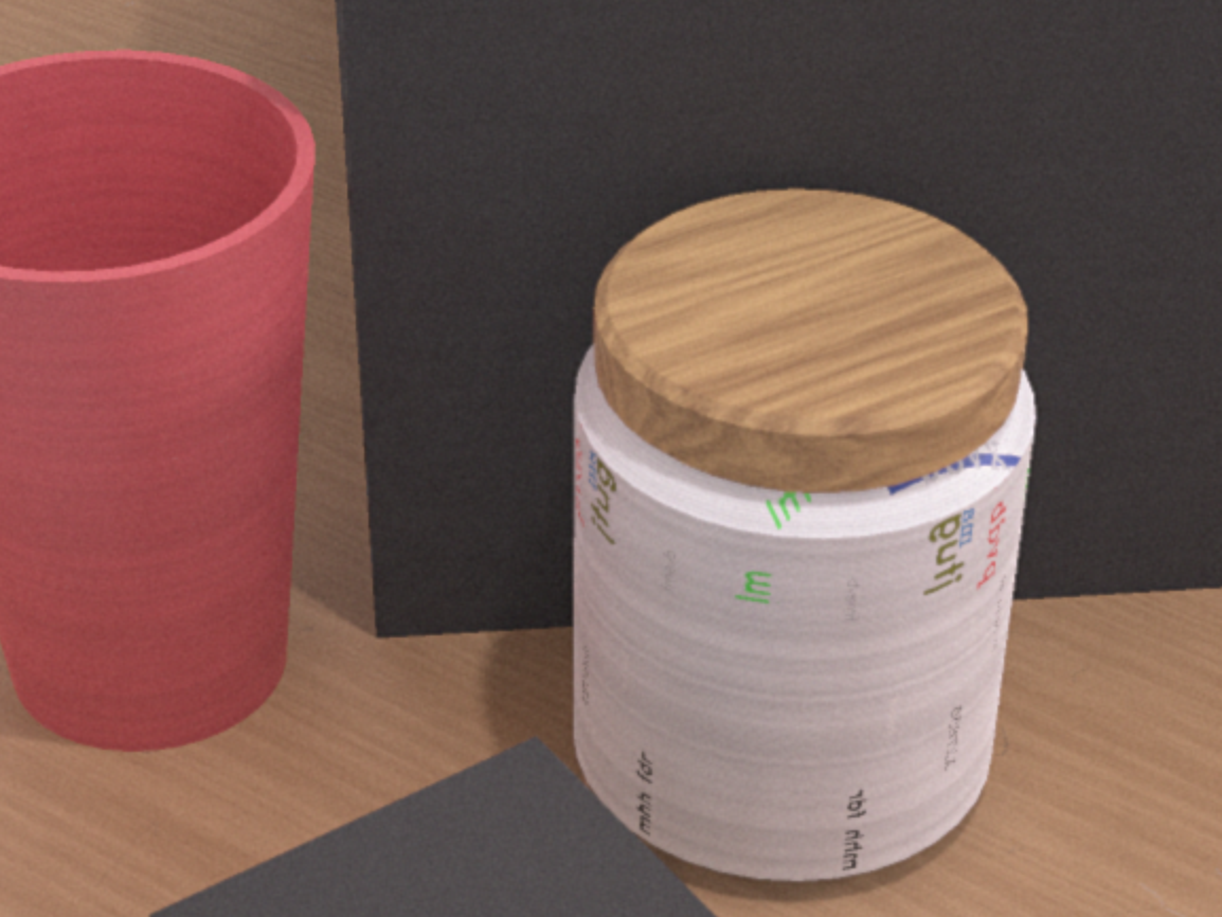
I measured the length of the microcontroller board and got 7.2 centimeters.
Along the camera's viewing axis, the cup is 46.8 centimeters out.
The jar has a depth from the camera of 45.2 centimeters.
